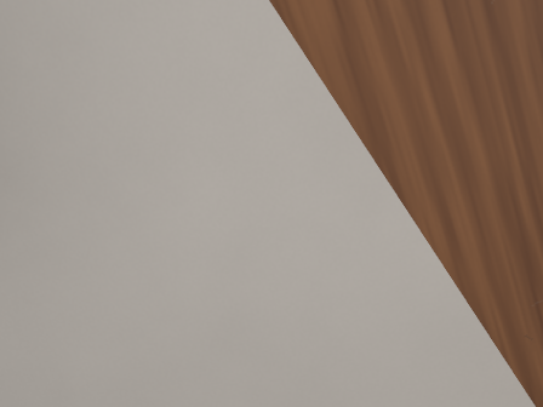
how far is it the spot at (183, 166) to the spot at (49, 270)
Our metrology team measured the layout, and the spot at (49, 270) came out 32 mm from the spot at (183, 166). 32 mm
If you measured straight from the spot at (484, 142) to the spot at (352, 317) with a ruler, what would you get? 38 mm
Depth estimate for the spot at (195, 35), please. 82 mm
